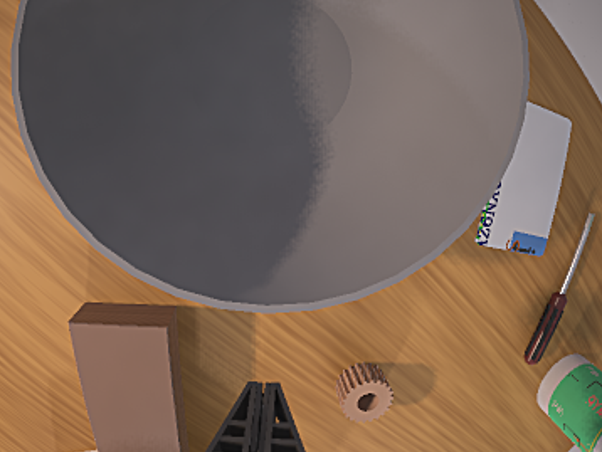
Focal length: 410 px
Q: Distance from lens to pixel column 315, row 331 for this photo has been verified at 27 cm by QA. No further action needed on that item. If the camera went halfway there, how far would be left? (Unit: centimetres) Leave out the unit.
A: 13.5
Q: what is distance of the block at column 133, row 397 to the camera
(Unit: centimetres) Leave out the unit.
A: 22.9
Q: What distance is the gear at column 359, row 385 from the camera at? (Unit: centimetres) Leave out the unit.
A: 25.6
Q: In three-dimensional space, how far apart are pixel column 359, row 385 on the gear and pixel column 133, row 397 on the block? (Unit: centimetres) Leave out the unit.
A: 15
